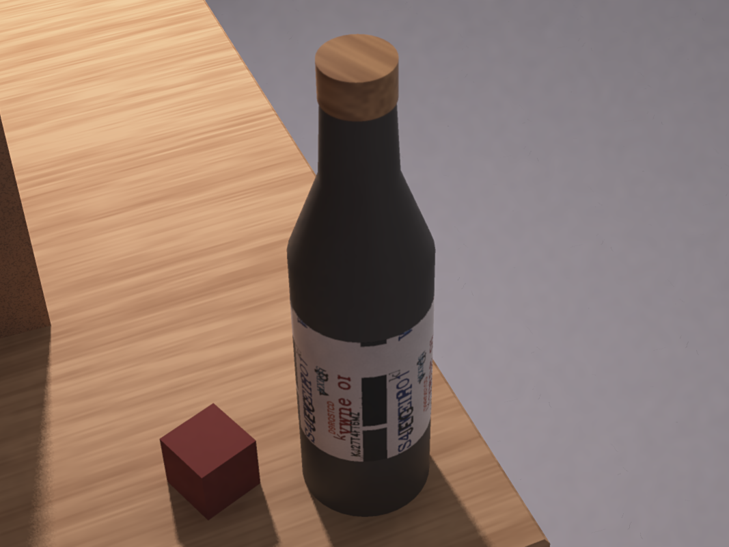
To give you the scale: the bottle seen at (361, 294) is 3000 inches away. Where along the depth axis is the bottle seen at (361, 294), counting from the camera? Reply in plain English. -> I think there's been a mix-up: it looks like 21.3 inches, not 3000 inches.
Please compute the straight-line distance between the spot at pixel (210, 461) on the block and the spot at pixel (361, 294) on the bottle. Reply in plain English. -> About 5.1 inches.
